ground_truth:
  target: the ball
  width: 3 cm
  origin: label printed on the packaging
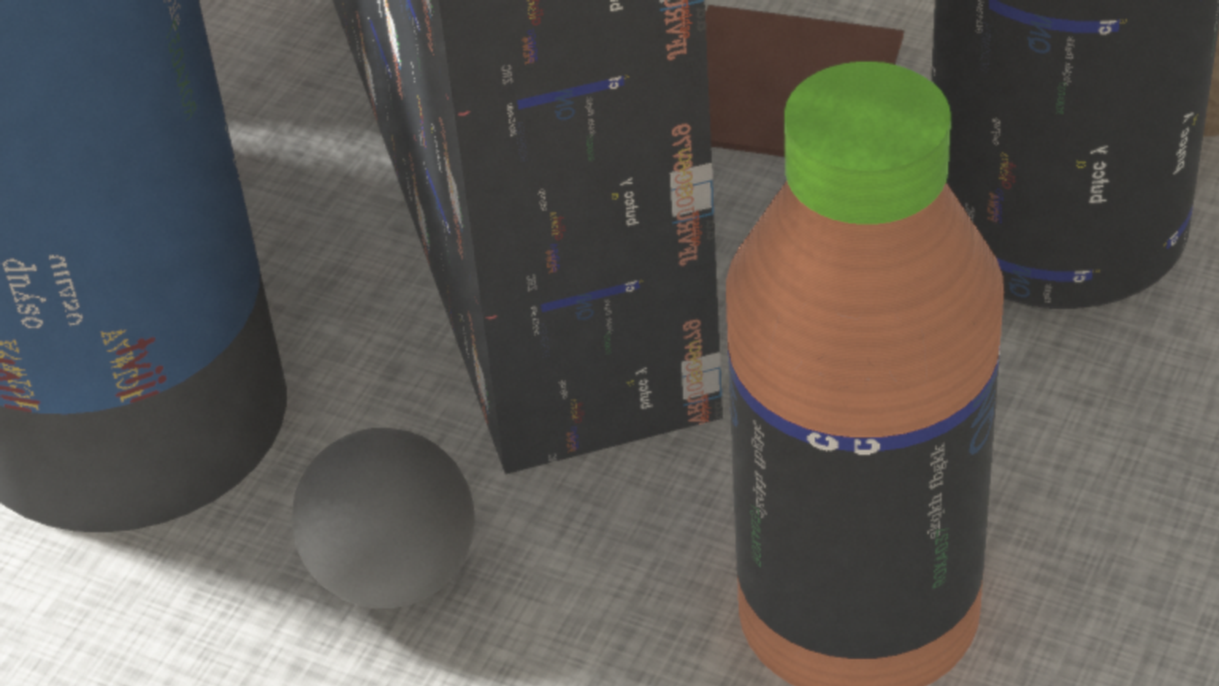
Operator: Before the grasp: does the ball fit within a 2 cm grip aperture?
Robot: No
